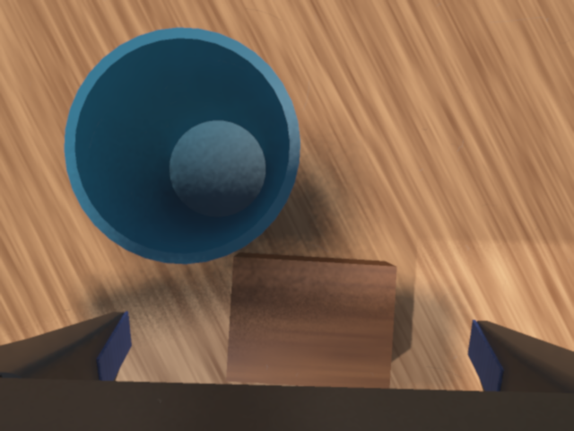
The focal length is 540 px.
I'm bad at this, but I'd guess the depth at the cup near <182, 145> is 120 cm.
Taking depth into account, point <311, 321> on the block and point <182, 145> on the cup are 9 cm apart.
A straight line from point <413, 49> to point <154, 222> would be 13.2 cm long.
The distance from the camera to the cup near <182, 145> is 22.7 cm.
